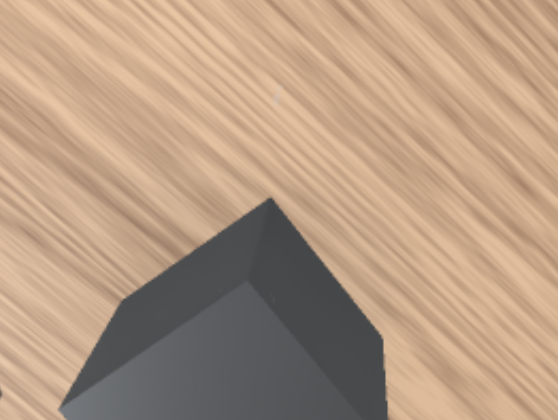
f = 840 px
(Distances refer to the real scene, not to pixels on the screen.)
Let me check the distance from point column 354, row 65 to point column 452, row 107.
0.7 inches.
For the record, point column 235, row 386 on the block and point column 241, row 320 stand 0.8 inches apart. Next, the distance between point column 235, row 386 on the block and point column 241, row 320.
0.8 inches.
